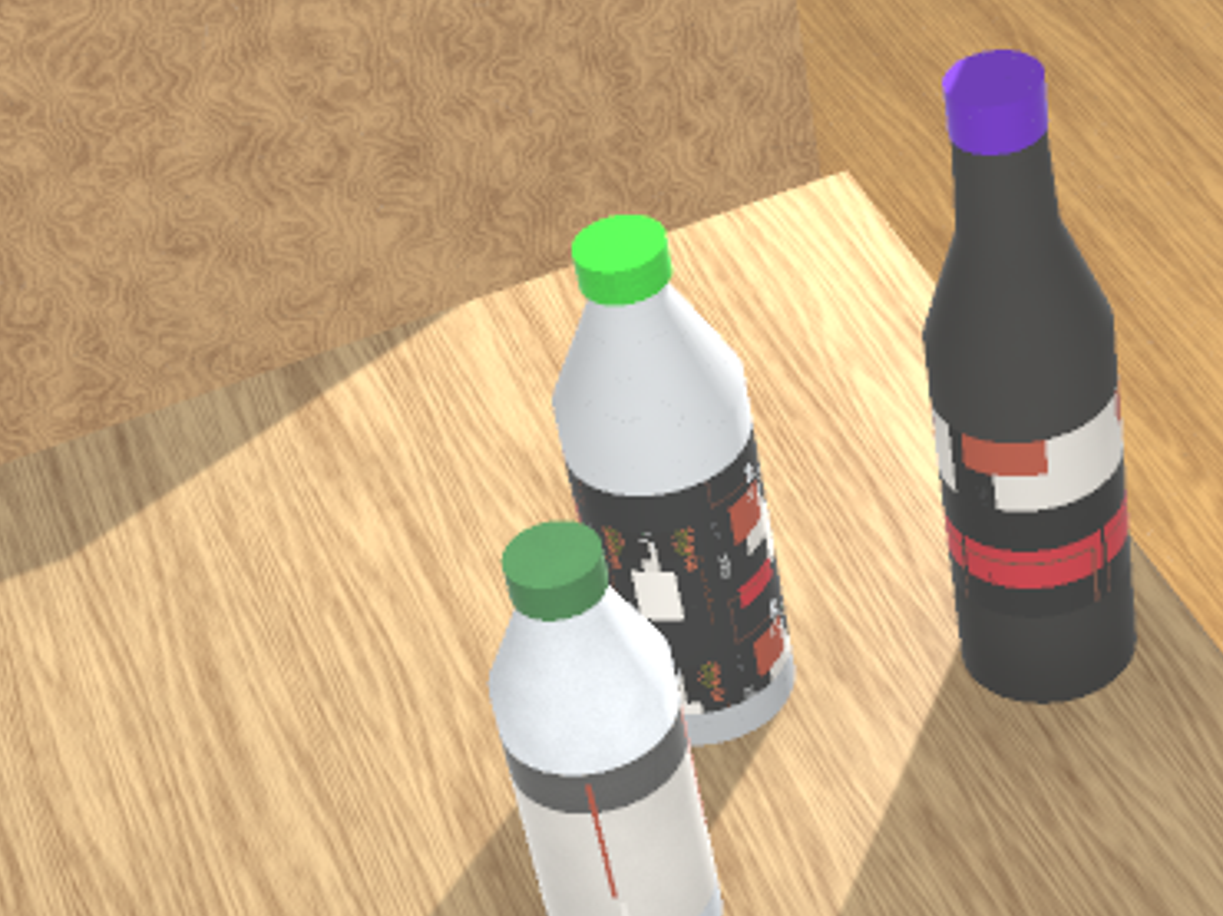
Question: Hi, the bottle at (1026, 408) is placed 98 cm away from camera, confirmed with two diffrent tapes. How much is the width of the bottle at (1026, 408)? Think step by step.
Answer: Depth ≈ 98.0 cm (as stated)
Edge pixels: (931, 386), (1115, 366)
Span in the image = sqrt((1115 - 931)^2 + (386 - 366)^2) = 185 px
Focal length ≈ 3130 px
Real span = depth * span in the image / focal length = 98.0 * 185 / 3130 = 5.8 cm
